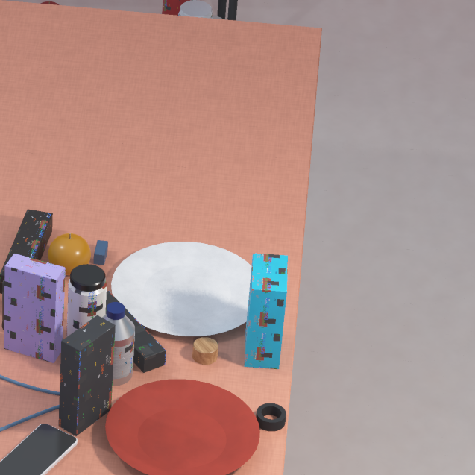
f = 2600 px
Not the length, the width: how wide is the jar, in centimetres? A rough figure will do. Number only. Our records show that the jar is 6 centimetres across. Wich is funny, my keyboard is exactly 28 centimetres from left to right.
6
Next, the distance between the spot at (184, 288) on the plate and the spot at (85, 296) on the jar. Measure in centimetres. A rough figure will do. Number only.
26
